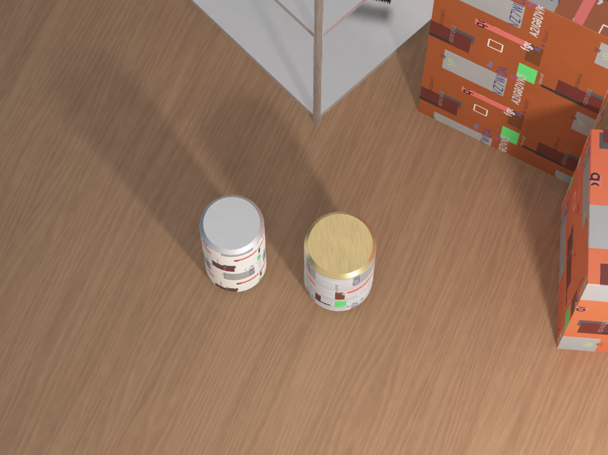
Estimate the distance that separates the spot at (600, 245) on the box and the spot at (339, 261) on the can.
0.27 metres
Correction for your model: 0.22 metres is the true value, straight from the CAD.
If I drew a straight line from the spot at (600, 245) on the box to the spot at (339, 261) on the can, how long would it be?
0.22 metres
